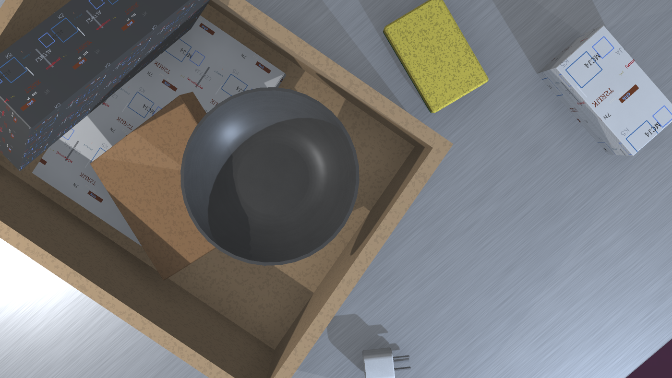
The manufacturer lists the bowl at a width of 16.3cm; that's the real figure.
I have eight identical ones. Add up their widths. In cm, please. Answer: It works out to 130.4cm.
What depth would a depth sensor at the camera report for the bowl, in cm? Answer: The distance between the lens and the bowl is 79.9cm.
